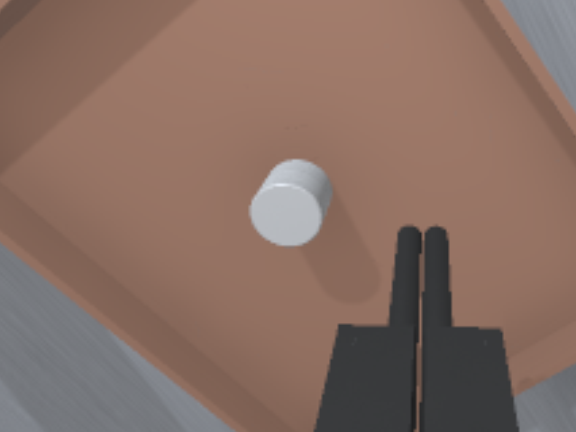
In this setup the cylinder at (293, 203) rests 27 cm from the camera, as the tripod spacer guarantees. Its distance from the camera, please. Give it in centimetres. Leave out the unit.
27

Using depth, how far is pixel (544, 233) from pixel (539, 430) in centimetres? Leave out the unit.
15.2

